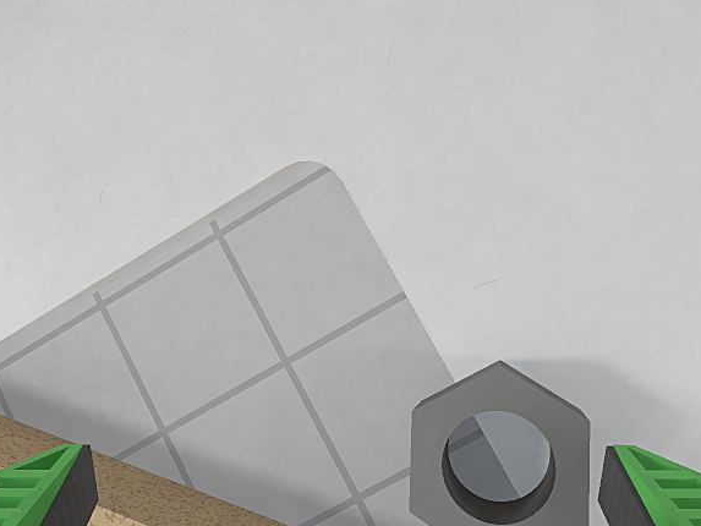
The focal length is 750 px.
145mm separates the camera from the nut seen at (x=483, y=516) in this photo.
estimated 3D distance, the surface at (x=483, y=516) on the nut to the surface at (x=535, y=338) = 39mm
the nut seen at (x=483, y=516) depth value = 145mm
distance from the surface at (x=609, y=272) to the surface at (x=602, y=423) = 32mm
